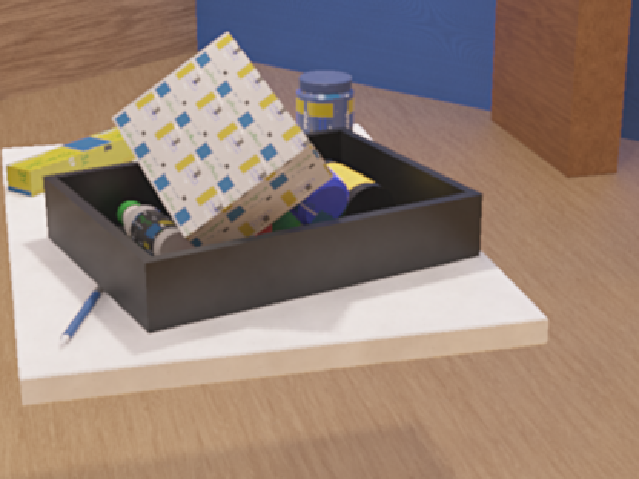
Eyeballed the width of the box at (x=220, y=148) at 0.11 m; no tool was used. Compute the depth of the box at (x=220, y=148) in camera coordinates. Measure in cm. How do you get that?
Physical size ≈ 15.6 cm
Edge pixels: (159, 194), (279, 104)
Apparent size = √((279 − 159)² + (194 − 104)²) = 150 px
Focal length ≈ 1310 px
Distance from the camera = focal length × physical size ÷ apparent size = 1310 × 15.6 ÷ 150 = 136.2 cm
